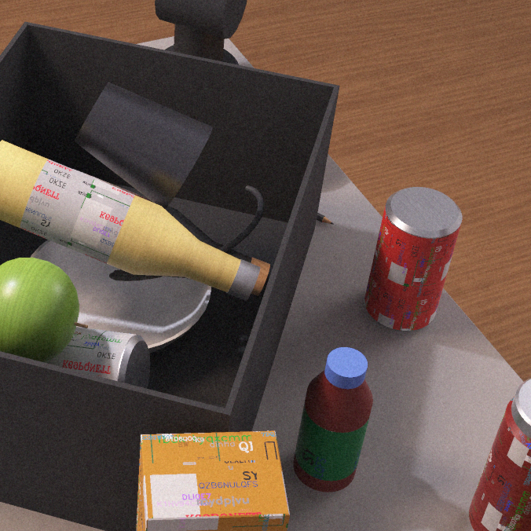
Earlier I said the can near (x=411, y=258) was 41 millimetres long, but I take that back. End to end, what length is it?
It's about 132 millimetres long.
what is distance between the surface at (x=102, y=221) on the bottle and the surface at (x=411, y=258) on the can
Around 274 millimetres, point to point.
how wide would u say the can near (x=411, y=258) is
64 millimetres, roughly.
